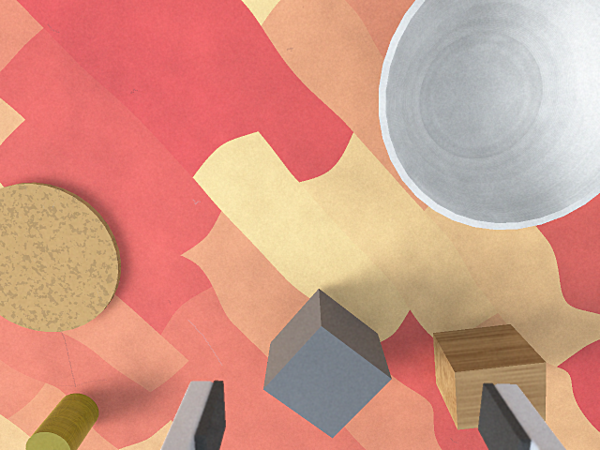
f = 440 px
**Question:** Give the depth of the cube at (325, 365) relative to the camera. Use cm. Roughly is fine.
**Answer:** approx. 21 centimetres

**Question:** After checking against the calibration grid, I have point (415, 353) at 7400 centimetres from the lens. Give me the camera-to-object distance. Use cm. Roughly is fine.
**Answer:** That 7400 centimetres doesn't fit this picture. I'd estimate 26 centimetres.

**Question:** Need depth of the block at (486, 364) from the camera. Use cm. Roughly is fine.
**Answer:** approx. 22 centimetres

